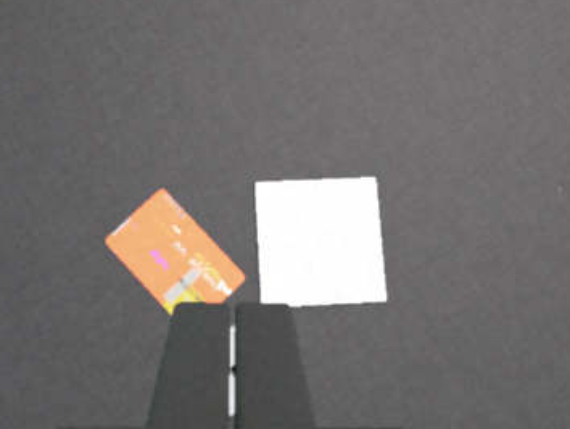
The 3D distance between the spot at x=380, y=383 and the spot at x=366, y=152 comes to 160 millimetres.
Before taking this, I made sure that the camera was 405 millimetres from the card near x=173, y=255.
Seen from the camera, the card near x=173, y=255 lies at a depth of 405 millimetres.
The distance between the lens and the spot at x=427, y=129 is 437 millimetres.
